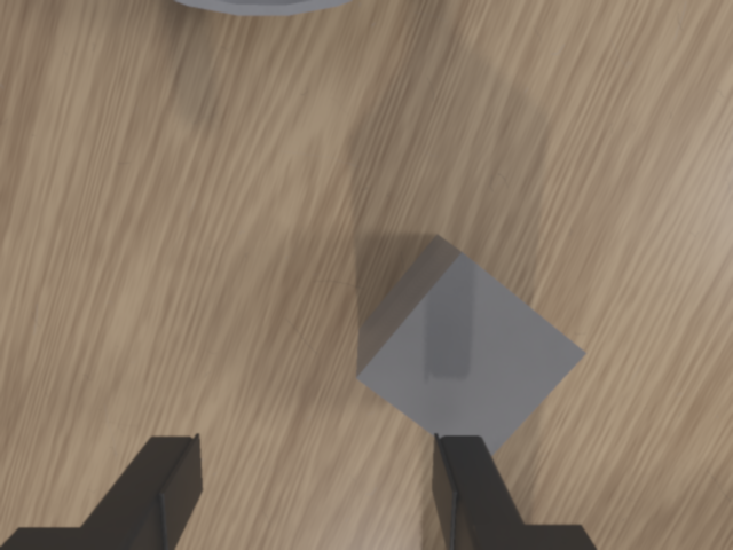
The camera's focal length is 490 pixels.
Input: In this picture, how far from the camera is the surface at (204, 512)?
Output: Depth: 23cm.
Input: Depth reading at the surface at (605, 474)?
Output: Looks like 22.7cm.
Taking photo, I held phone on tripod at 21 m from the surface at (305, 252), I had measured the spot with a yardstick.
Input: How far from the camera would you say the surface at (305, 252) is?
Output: About 20.7cm, going by the photo. Is 21 m a typo?
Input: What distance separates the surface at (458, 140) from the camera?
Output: 19.8cm, roughly.
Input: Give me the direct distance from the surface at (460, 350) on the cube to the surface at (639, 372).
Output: They're about 10.9cm apart.
